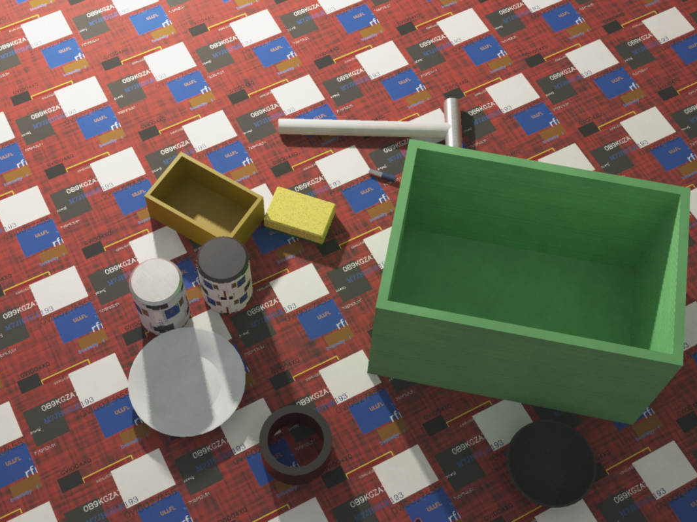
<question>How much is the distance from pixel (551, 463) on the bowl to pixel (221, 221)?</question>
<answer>About 0.61 metres.</answer>
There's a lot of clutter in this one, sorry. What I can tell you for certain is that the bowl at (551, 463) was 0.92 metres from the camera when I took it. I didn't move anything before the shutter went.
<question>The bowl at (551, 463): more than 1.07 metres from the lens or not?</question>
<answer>no</answer>
